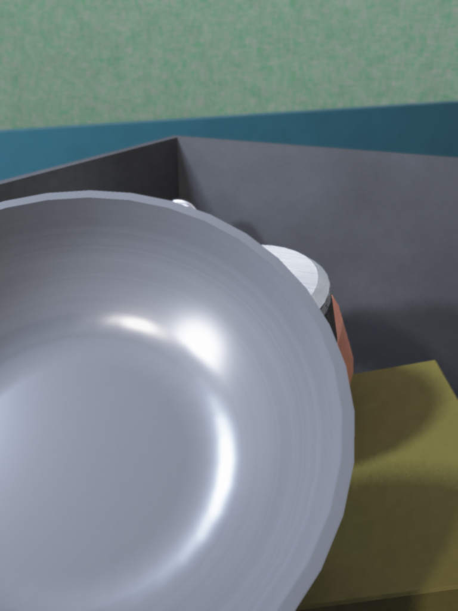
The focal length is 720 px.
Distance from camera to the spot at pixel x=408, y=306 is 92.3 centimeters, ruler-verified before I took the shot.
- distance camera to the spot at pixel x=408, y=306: 92.3 centimeters
